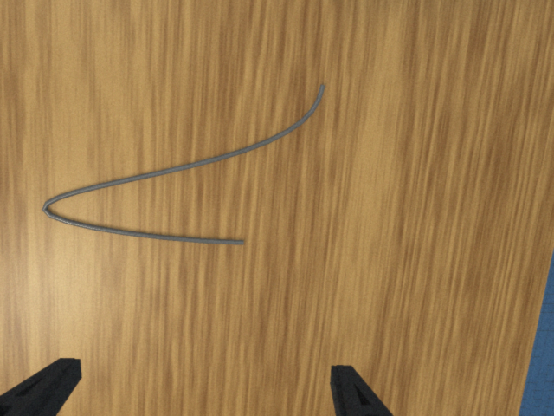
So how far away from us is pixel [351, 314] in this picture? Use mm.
414 millimetres
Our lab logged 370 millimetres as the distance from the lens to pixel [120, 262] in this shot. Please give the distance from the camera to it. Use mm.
370 millimetres
